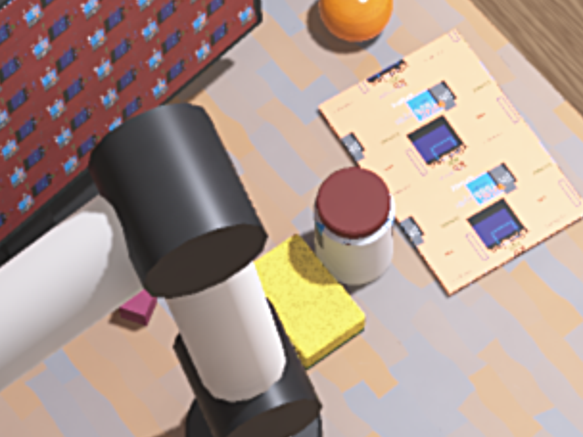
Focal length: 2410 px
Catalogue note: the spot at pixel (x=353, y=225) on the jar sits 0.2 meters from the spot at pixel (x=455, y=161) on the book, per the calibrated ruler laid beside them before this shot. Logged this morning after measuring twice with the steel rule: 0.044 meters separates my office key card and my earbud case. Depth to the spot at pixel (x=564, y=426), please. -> 2.39 meters
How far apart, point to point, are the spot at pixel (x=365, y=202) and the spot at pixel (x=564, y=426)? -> 0.3 meters
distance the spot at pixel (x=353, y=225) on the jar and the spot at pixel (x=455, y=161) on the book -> 0.2 meters
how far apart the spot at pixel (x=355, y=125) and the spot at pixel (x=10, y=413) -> 0.47 meters
